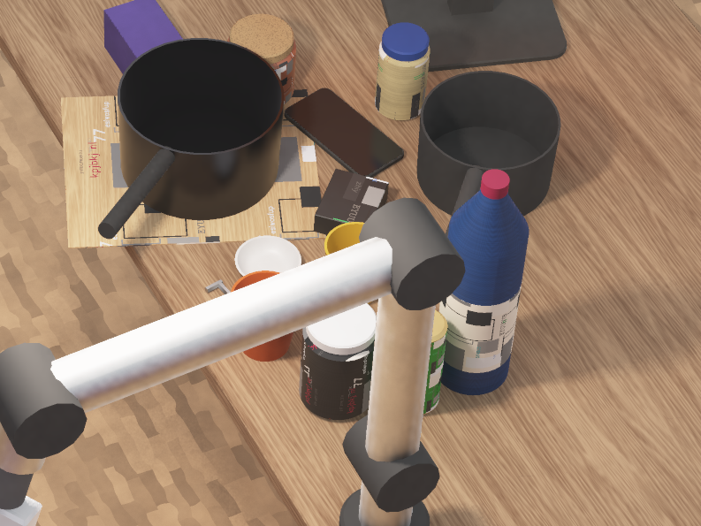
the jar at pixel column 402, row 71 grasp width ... 0.2 feet
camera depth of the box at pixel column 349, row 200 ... 11.1 feet
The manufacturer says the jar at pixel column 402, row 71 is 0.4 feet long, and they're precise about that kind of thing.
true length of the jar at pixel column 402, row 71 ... 0.4 feet
